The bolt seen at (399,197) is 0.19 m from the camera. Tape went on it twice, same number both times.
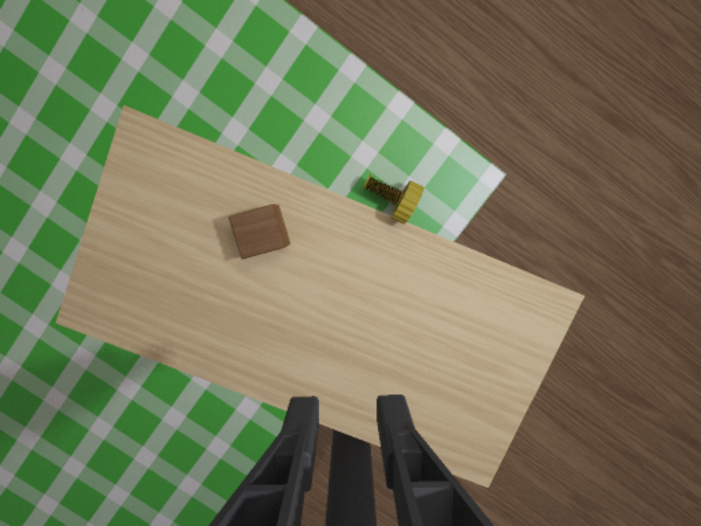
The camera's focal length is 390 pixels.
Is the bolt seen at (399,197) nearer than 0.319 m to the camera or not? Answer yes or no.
Yes.
